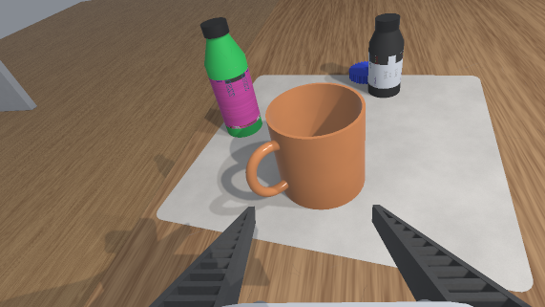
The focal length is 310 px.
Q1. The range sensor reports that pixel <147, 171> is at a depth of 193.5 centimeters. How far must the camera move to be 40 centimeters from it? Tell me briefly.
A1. That comes to 153.5 centimeters.

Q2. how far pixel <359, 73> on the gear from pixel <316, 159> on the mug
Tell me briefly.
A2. Straight-line distance, pixel <359, 73> on the gear to pixel <316, 159> on the mug: 35.5 centimeters.

